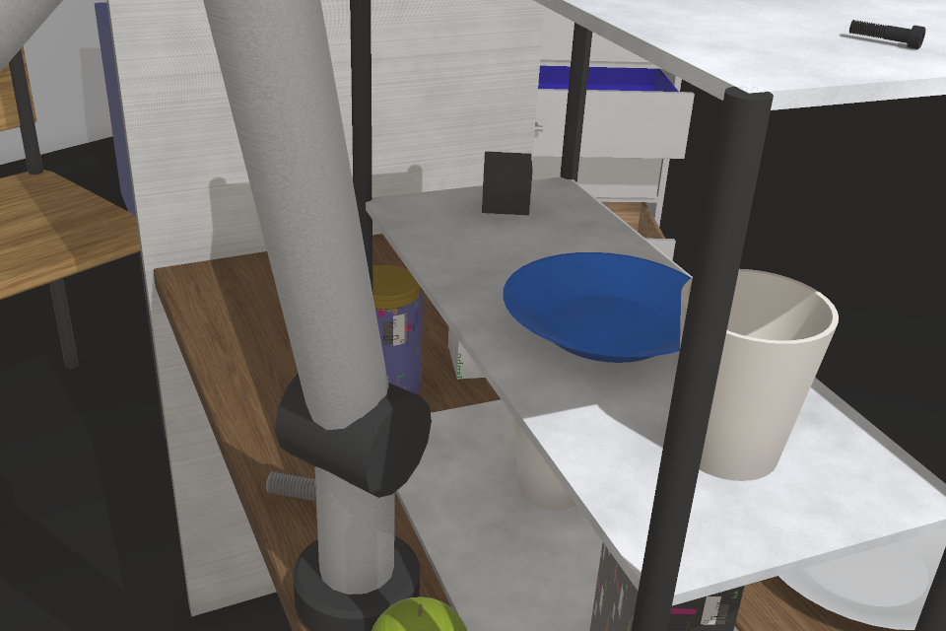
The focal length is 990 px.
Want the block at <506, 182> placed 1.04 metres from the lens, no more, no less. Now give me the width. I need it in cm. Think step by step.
Distance from the camera ≈ 84.2 cm
Edges: (483, 182), (530, 184)
Size in the image = √((530 - 483)² + (184 - 182)²) = 47 px
Physical size = distance from the camera · size in the image / focal length = 84.2 · 47 / 990 = 4.0 cm
